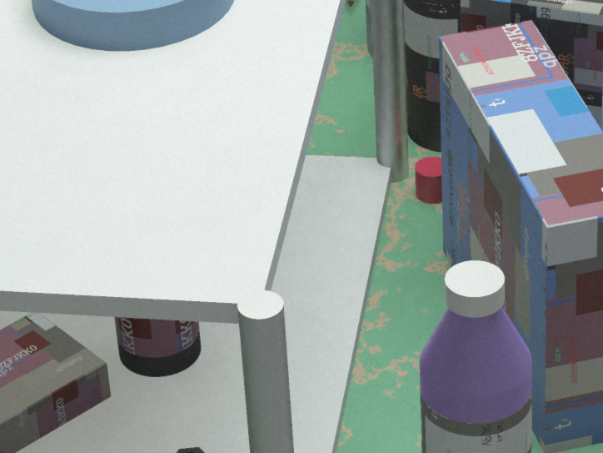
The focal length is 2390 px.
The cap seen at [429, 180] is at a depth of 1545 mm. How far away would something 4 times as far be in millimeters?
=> 6180 mm
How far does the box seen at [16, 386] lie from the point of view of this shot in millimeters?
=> 1369 mm
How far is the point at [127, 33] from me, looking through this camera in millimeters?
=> 1258 mm
